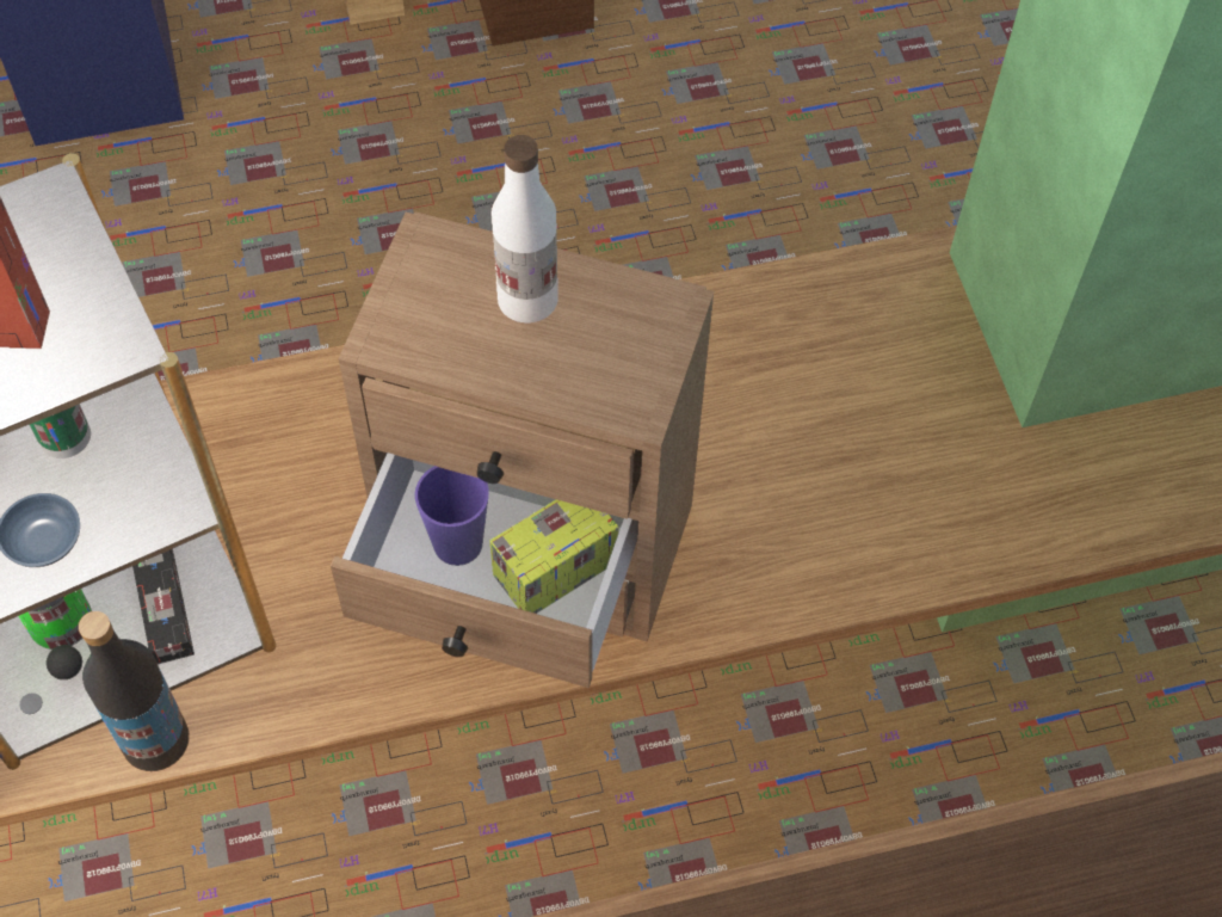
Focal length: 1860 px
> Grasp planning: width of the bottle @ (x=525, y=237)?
About 0.06 m across.
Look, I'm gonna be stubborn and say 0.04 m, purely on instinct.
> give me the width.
It measures about 0.06 m.
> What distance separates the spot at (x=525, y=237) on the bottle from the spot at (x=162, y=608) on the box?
I get 0.7 m.
